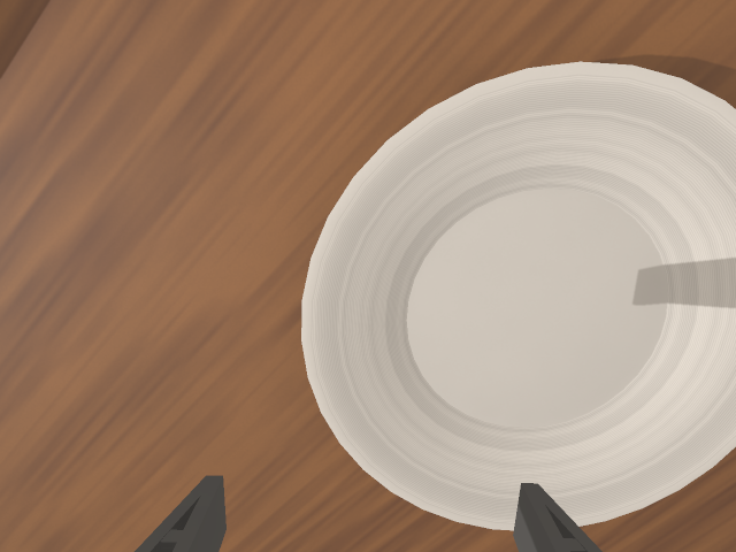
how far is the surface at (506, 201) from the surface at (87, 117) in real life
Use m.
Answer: About 0.137 m.
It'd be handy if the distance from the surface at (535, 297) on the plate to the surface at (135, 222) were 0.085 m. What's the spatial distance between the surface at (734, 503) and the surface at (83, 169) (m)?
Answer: About 0.28 m.
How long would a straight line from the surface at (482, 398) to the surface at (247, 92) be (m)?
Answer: About 0.134 m.
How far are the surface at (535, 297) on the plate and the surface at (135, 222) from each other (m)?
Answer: About 0.14 m.
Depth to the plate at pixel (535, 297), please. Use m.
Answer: About 0.156 m.
